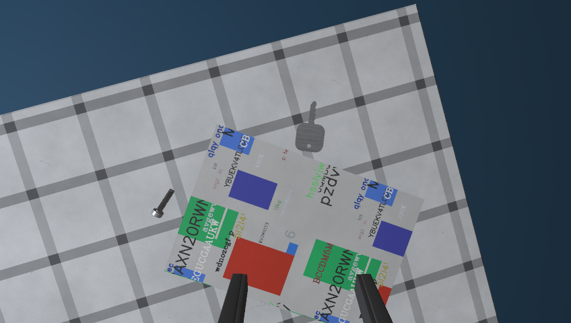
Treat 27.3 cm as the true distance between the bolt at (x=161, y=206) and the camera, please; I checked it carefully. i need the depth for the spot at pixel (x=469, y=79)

132.7 cm

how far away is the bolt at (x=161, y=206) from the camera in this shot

27.3 cm

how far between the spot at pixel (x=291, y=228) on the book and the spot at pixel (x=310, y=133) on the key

9.2 cm

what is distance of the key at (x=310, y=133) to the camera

28.4 cm

